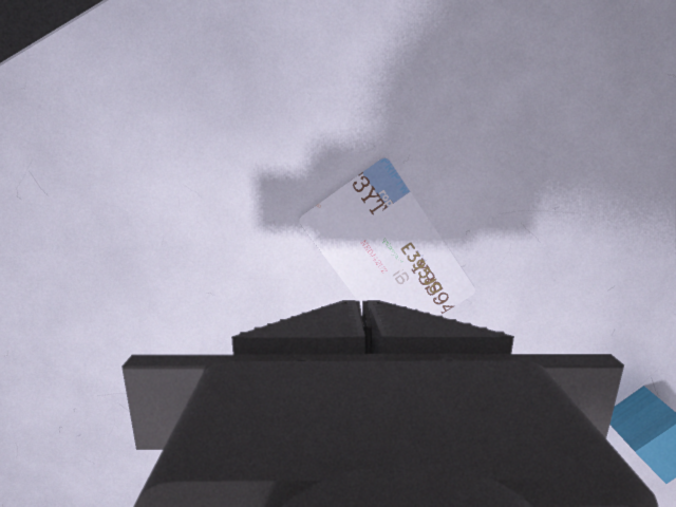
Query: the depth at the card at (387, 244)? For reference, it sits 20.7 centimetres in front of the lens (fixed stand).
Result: 20.7 centimetres
